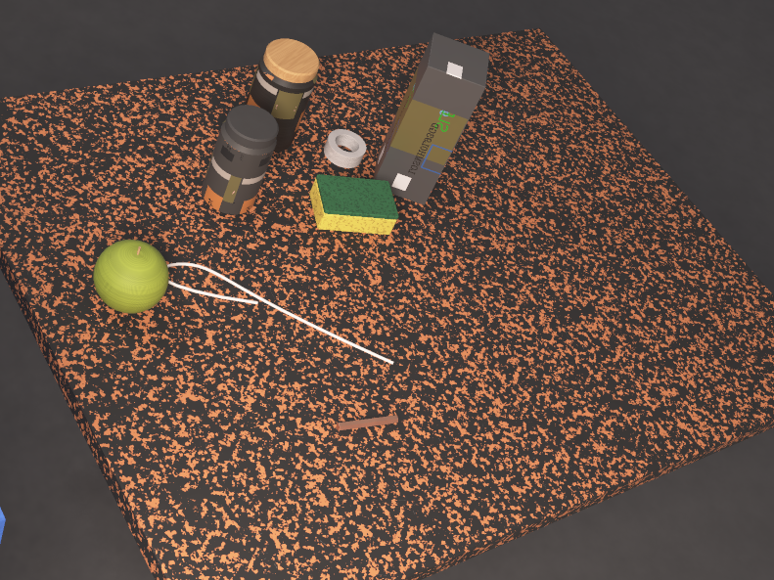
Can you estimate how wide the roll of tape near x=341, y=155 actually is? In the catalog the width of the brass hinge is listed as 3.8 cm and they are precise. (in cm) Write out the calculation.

Distance ≈ 154.4 cm
Endpoints: (327, 141), (362, 156)
Span in the image = √((362 − 327)² + (156 − 141)²) = 38 px
Focal length ≈ 1220 px
Physical span = distance × span in the image / focal length = 154.4 × 38 / 1220 = 4.8 cm
